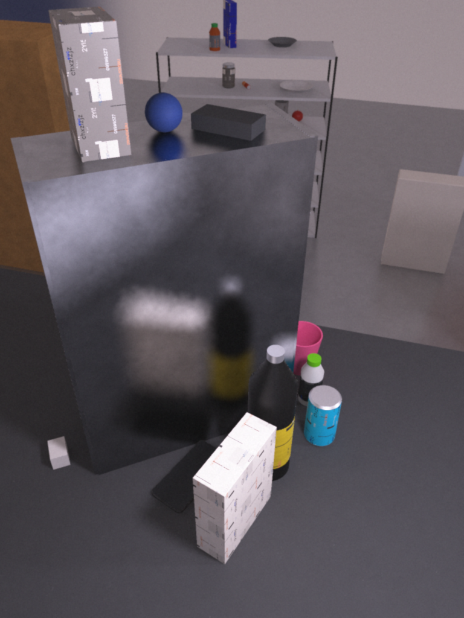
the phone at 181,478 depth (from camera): 108.7 centimetres
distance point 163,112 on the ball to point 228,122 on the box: 9.7 centimetres
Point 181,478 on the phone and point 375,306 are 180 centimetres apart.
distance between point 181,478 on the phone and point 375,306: 180 centimetres
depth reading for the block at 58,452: 111.7 centimetres
